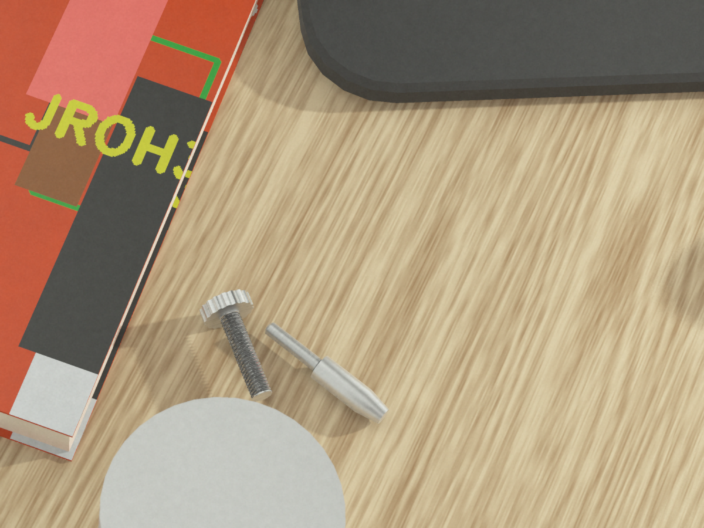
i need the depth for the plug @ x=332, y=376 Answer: That's 23.7 inches.
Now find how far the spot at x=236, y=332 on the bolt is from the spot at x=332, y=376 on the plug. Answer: It comes to 1.1 inches.
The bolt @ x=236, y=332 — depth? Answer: The bolt @ x=236, y=332 sits about 23.7 inches away.
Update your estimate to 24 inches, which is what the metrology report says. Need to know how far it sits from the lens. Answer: The depth is 24 inches.
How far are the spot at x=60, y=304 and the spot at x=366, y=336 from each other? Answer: Straight line: 3.4 inches.
